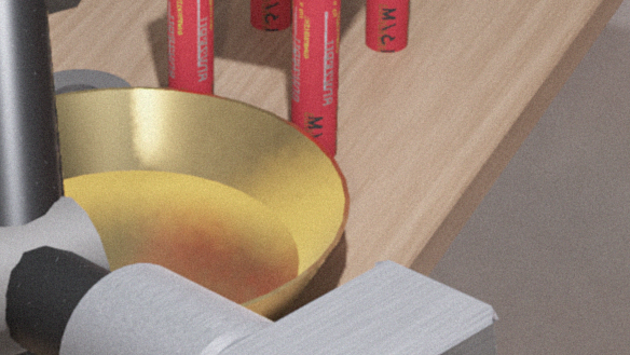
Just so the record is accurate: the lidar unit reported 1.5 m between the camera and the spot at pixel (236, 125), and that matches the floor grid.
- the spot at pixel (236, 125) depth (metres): 1.5
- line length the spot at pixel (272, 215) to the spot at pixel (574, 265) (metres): 1.4
